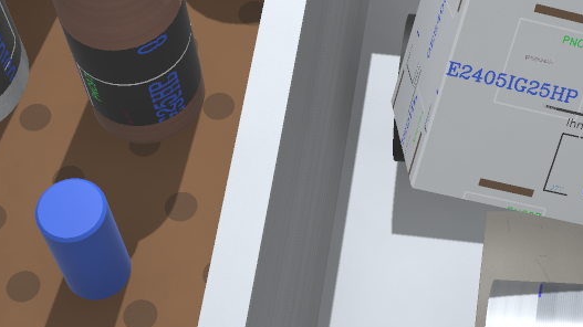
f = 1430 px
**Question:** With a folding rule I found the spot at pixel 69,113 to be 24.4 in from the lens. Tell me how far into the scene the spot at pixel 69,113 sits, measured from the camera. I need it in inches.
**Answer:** The camera is 24.4 in from the spot at pixel 69,113.

